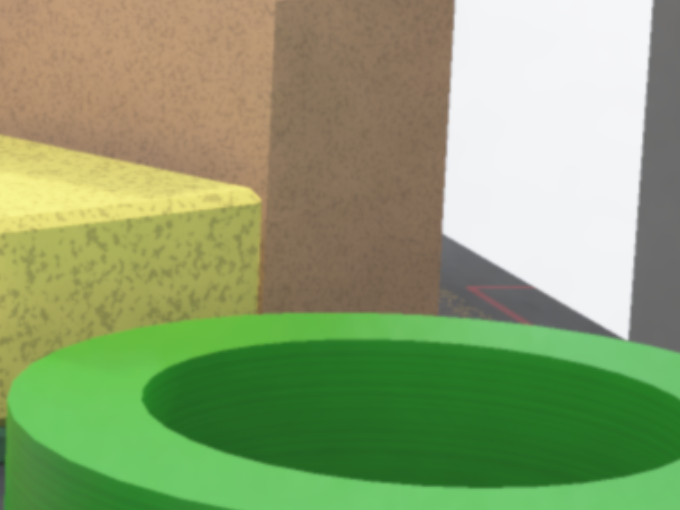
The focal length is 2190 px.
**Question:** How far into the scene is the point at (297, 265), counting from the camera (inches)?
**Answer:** 15.8

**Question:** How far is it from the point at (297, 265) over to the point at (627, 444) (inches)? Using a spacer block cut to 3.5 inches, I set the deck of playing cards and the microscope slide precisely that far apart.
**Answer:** 3.7

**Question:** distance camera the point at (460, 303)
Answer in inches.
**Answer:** 18.9

